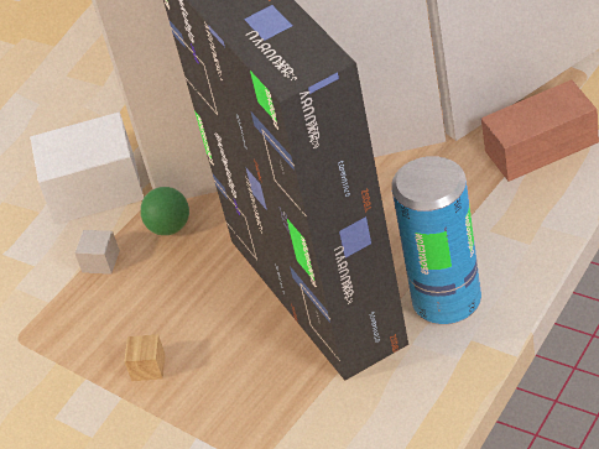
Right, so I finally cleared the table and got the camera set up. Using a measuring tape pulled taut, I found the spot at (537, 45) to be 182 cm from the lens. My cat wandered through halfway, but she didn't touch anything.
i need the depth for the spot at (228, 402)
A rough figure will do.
About 165 cm

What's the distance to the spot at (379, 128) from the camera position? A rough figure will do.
About 181 cm

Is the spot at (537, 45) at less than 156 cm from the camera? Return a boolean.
False

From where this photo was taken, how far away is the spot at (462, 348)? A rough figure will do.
About 165 cm

